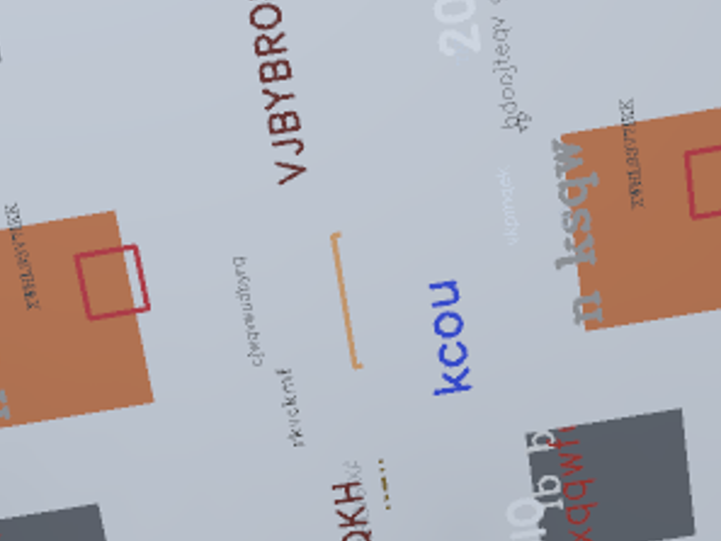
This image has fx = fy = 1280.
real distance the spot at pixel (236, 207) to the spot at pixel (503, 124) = 30 millimetres
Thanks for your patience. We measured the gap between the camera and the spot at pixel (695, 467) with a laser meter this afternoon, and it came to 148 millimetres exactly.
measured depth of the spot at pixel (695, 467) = 148 millimetres
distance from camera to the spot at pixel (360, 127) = 135 millimetres
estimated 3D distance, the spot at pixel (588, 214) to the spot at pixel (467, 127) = 16 millimetres
